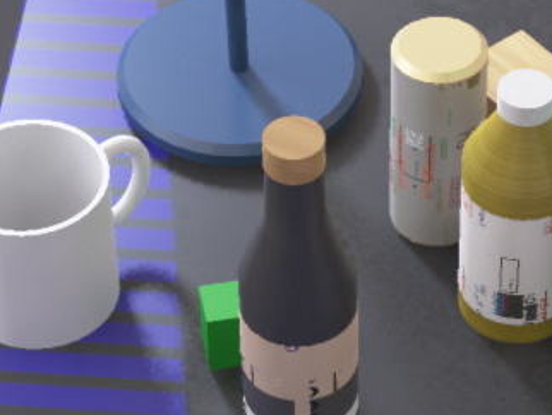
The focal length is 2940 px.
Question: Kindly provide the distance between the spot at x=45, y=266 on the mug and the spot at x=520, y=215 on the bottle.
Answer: In the real scene, the spot at x=45, y=266 on the mug and the spot at x=520, y=215 on the bottle are separated by 0.8 feet, point to point.

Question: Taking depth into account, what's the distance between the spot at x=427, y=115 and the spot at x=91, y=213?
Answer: The straight-line distance between the spot at x=427, y=115 and the spot at x=91, y=213 is 0.6 feet.

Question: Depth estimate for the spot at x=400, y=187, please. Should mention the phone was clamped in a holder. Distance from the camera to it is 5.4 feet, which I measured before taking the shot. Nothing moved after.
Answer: The range from the camera to the spot at x=400, y=187 is 5.4 feet.

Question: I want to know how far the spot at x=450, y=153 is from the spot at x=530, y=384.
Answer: A straight line from the spot at x=450, y=153 to the spot at x=530, y=384 would be 0.4 feet long.

